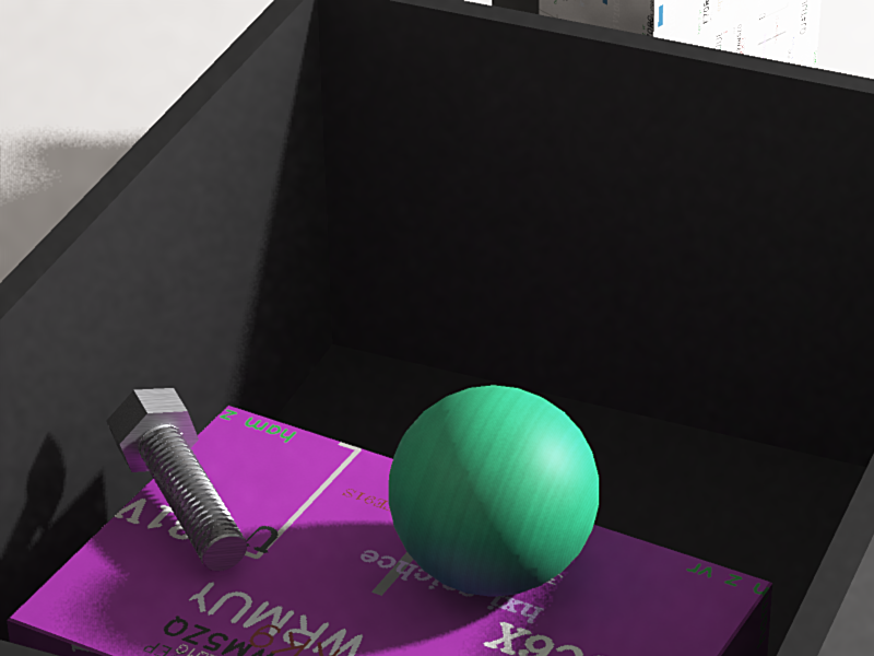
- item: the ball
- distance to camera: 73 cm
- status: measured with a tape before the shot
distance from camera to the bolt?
78.3 cm.

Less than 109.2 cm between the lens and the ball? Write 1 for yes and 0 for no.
1

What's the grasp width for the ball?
5.4 cm.

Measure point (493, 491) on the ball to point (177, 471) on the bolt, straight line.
10.3 cm.

